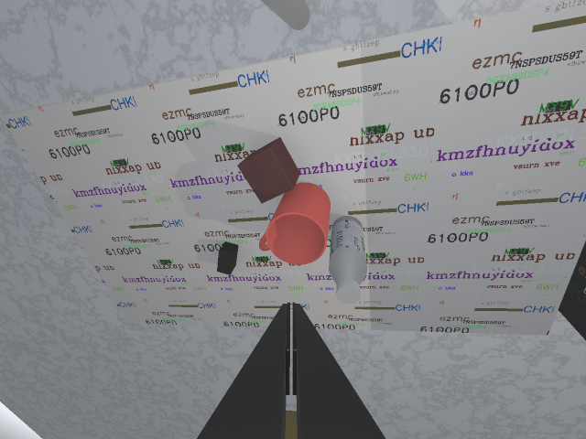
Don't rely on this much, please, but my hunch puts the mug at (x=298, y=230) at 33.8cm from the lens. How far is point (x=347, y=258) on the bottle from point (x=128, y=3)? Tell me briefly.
That's roughly 140.5cm.
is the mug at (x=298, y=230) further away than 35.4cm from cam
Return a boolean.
true
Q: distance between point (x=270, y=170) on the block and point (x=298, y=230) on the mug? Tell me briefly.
It's about 13.7cm.
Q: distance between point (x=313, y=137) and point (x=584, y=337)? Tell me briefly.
Close to 63.5cm.
